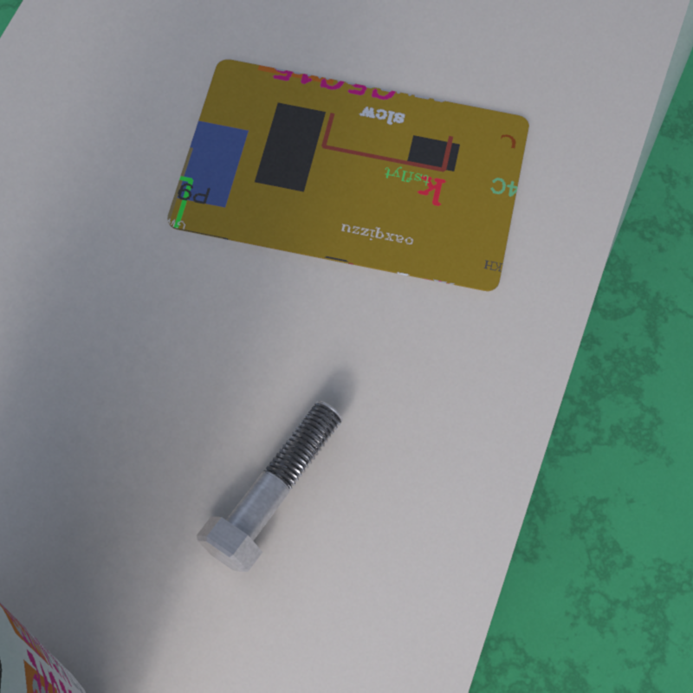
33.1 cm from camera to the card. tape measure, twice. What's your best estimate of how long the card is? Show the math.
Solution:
Distance from the camera = 33.1 cm (from the question)
Edge pixels: (191, 141), (514, 205)
Span in pixels = sqrt((514 - 191)^2 + (205 - 141)^2) = 329 px
Focal length: about 1280 px
Physical span = distance from the camera * span in pixels / focal length = 33.1 * 329 / 1280 = 8.5 cm
